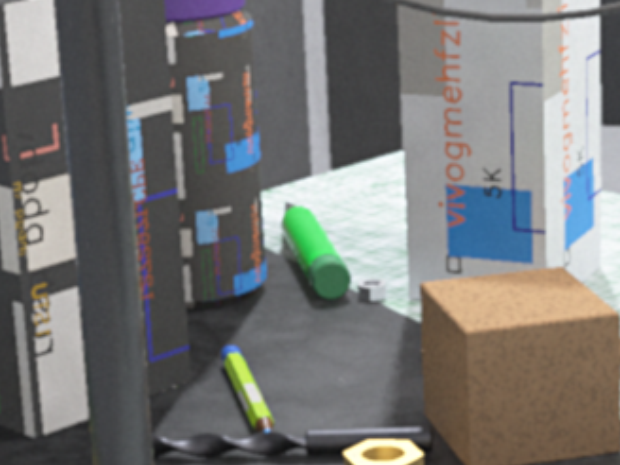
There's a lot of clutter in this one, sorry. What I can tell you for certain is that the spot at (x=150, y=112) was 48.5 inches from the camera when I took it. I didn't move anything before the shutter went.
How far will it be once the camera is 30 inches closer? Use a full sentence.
It works out to 18.5 inches.
